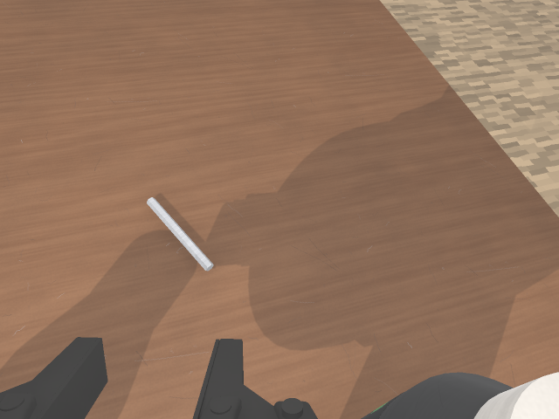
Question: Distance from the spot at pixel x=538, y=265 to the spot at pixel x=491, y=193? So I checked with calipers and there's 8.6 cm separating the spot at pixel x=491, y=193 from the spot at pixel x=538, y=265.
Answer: 8.6 cm.

